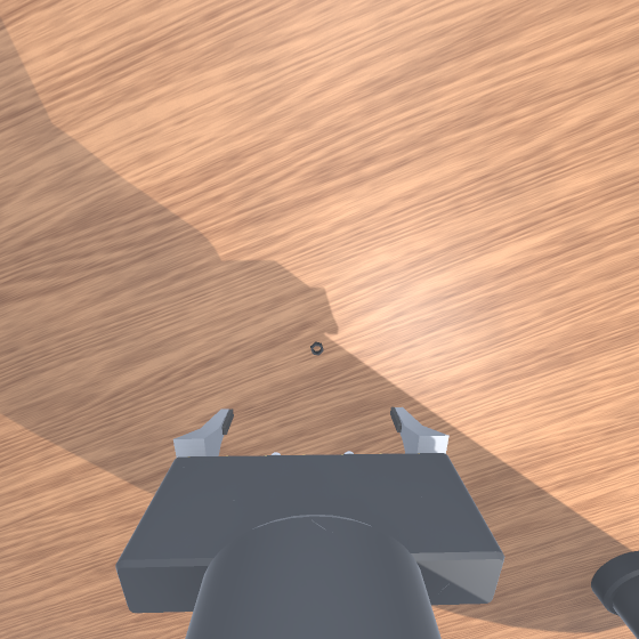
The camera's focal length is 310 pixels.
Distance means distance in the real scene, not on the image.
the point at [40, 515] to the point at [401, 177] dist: 45.6 cm
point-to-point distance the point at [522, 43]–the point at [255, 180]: 19.2 cm
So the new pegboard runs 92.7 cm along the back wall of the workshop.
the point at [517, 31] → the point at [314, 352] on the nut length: 25.3 cm
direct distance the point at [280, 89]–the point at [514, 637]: 67.7 cm
